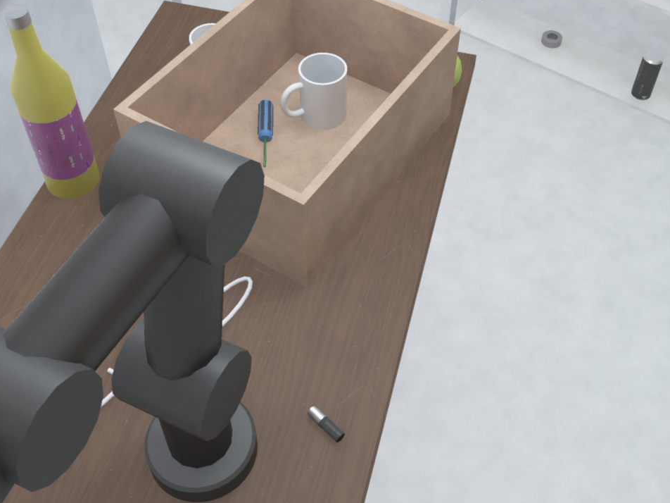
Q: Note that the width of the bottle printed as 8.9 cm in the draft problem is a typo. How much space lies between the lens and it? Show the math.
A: Physical span ≈ 7.6 cm
Edge pixels: (17, 111), (73, 89)
Span in pixels = sqrt((73 - 17)^2 + (111 - 89)^2) = 60 px
Focal length ≈ 870 px
Distance from the camera = focal length * physical span / span in pixels = 870 * 7.6 / 60 = 110.2 cm
